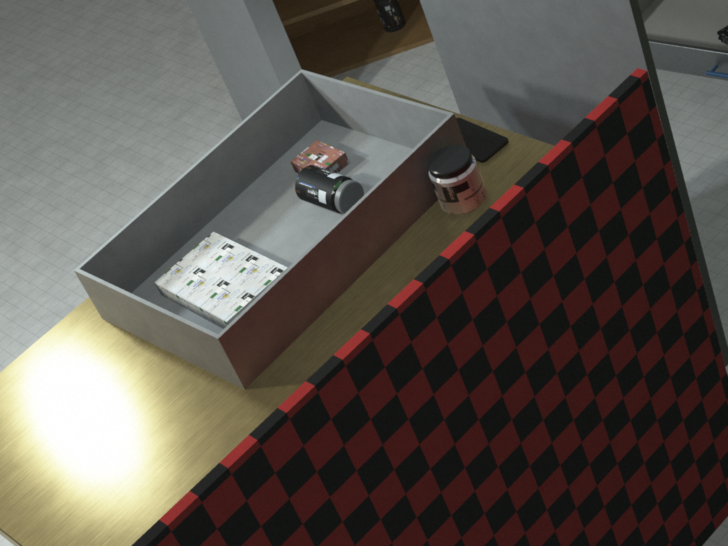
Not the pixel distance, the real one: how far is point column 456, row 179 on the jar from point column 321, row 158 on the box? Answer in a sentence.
A straight line from point column 456, row 179 on the jar to point column 321, row 158 on the box would be 0.36 m long.
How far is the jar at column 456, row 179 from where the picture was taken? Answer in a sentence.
Measured from the camera, the jar at column 456, row 179 is 2.84 m away.
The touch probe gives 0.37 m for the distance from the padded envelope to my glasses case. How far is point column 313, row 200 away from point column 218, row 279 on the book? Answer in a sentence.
As the crow flies, point column 218, row 279 on the book to point column 313, row 200 is 0.23 m.
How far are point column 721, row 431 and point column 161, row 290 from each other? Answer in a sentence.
In the real scene, point column 721, row 431 and point column 161, row 290 are separated by 1.07 m, point to point.
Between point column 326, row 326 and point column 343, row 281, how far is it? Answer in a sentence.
The straight-line distance between point column 343, row 281 and point column 326, row 326 is 0.09 m.
